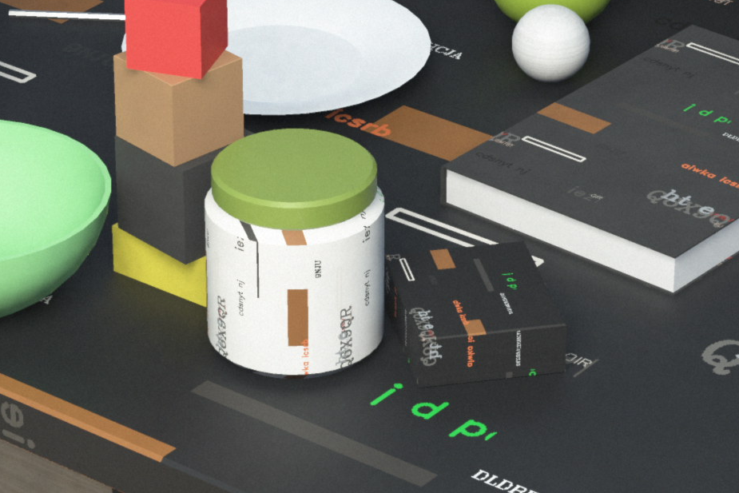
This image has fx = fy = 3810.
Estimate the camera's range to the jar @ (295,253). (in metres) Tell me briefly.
The depth of the jar @ (295,253) is 1.78 metres.
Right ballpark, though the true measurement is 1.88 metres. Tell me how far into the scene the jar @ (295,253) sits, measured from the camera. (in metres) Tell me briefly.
The jar @ (295,253) has a depth from the camera of 1.88 metres.
